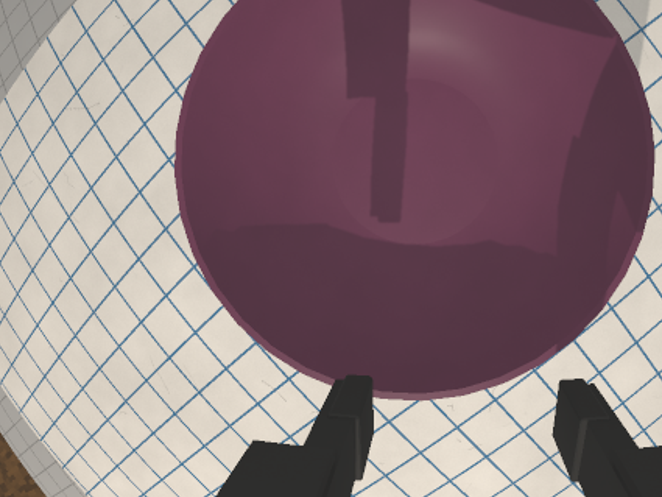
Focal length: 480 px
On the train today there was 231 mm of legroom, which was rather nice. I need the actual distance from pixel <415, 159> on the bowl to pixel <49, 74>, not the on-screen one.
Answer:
215 mm
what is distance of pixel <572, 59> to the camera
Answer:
156 mm
